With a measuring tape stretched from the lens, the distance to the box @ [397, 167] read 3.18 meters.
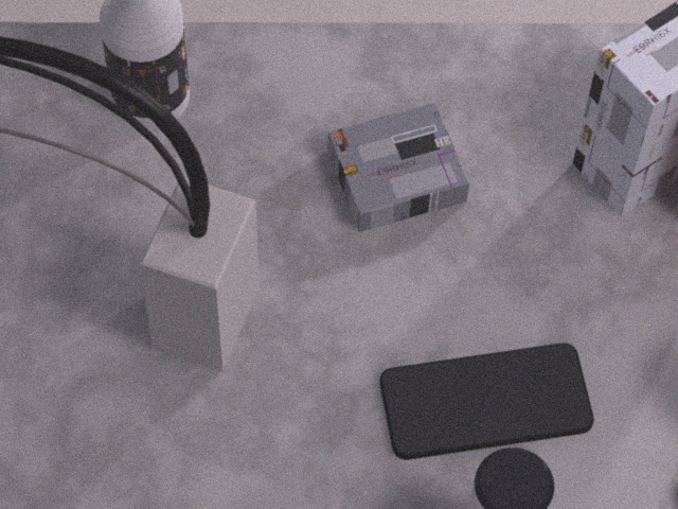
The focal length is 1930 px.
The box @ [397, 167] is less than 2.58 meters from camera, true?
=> nope
